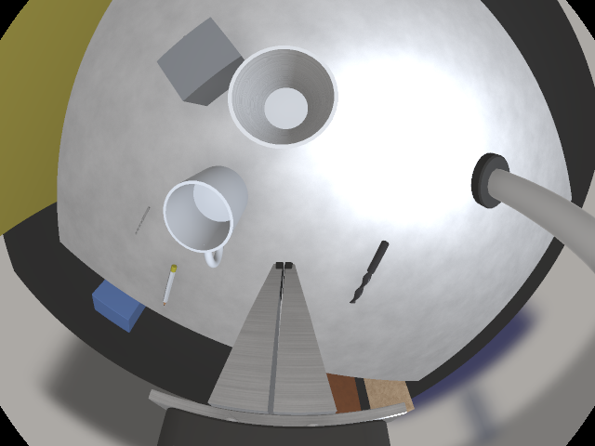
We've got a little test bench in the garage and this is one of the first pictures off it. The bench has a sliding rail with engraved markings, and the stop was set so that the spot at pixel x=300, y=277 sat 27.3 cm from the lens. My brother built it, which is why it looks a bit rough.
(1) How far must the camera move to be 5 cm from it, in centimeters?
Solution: 22.3 cm.
